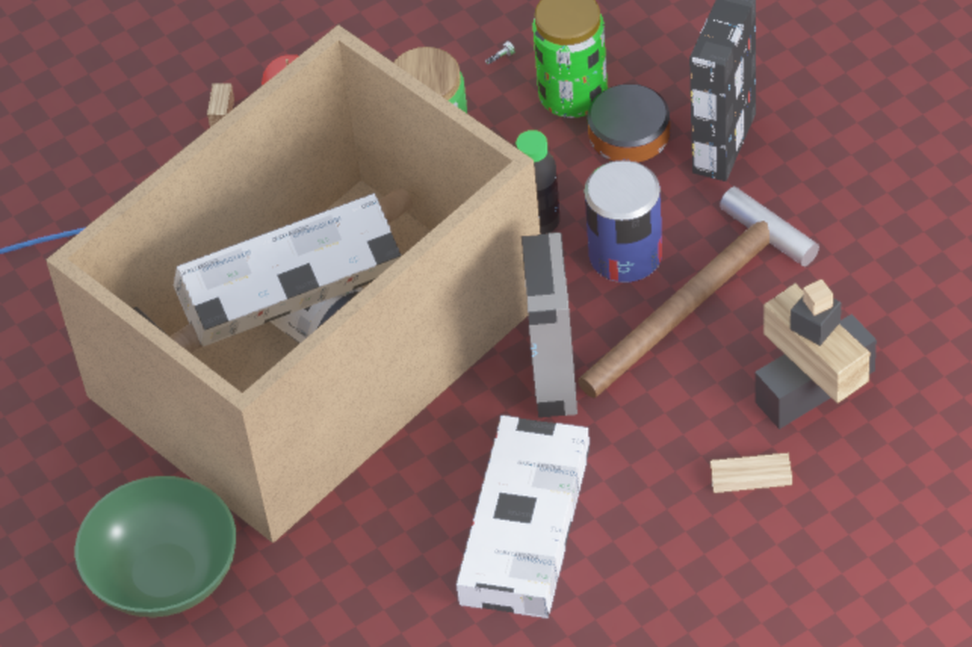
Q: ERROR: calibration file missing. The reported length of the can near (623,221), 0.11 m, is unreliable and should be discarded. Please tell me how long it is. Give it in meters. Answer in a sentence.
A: I'd say 0.12 m.
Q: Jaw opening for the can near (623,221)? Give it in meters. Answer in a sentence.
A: My estimate is 0.07 m.
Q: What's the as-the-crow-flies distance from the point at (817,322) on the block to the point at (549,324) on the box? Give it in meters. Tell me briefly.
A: Estimated: 0.25 m.
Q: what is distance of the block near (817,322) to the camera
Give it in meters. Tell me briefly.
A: Approximately 2.96 m.
